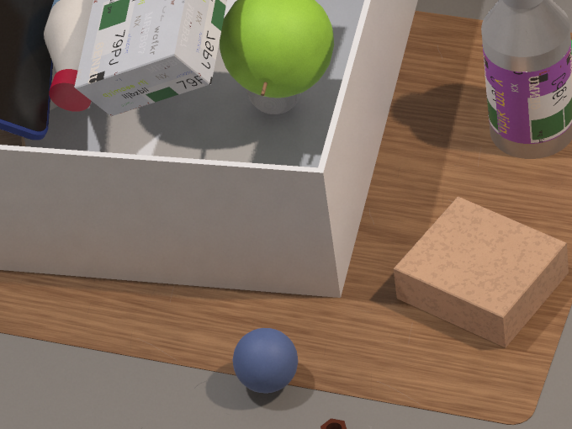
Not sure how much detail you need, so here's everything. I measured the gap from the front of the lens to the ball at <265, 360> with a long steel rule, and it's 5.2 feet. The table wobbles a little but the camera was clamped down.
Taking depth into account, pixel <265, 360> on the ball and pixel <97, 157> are 0.5 feet apart.
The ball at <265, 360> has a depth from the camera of 5.2 feet.
